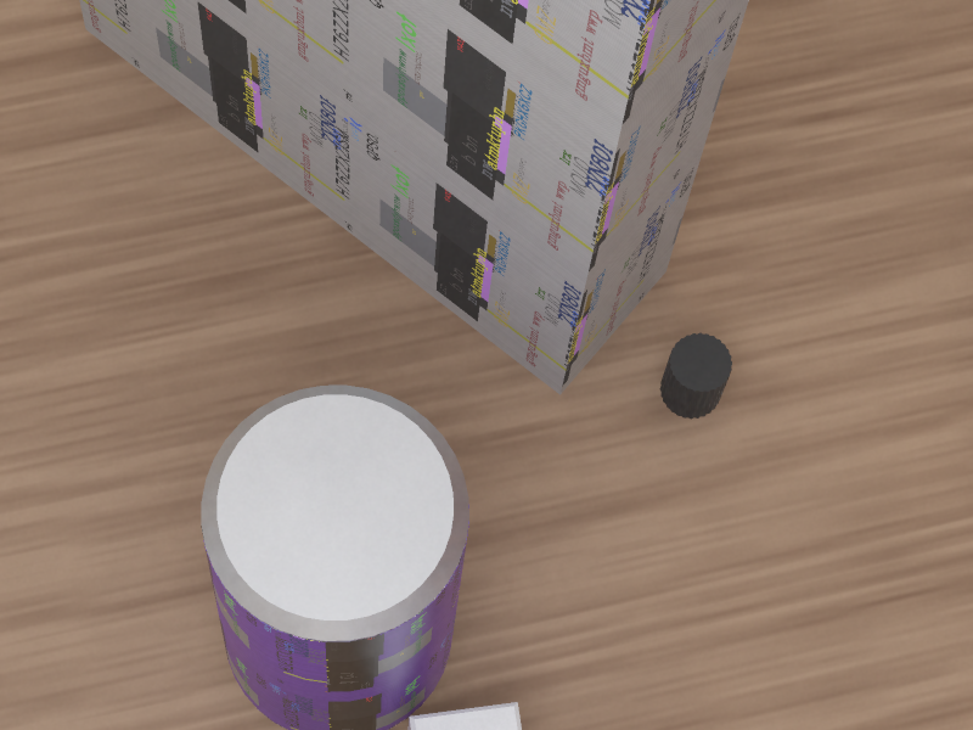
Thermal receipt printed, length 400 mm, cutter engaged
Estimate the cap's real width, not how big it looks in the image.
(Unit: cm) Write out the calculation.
Depth: about 71.4 cm
Edges: (667, 365), (724, 386)
Size in the image = sqrt((724 - 667)^2 + (386 - 365)^2) = 61 px
Focal length: about 2420 px
Physical size = depth * size in the image / focal length = 71.4 * 61 / 2420 = 1.8 cm
